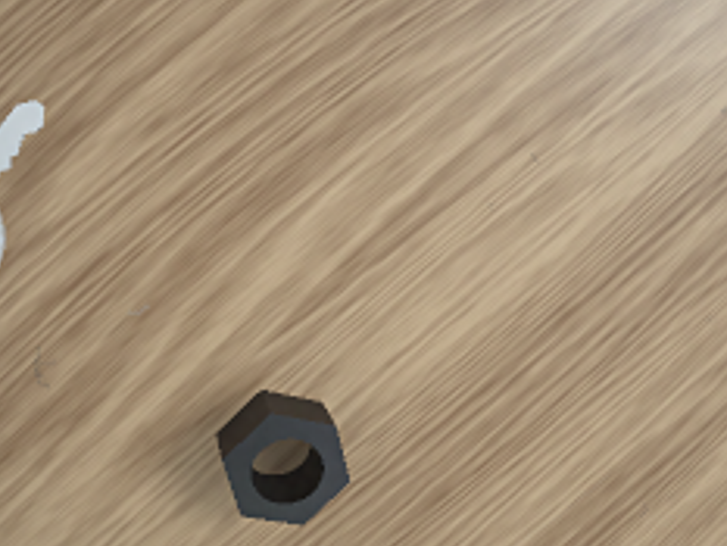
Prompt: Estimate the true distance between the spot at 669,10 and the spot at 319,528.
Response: The straight-line distance between the spot at 669,10 and the spot at 319,528 is 15.9 centimeters.

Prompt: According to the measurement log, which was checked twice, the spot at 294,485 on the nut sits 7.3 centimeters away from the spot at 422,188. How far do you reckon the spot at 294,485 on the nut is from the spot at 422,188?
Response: The segment joining the spot at 294,485 on the nut and the spot at 422,188 has a length of 7.3 centimeters.

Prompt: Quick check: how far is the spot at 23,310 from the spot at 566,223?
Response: A string stretched from the spot at 23,310 to the spot at 566,223 would measure 12.6 centimeters.

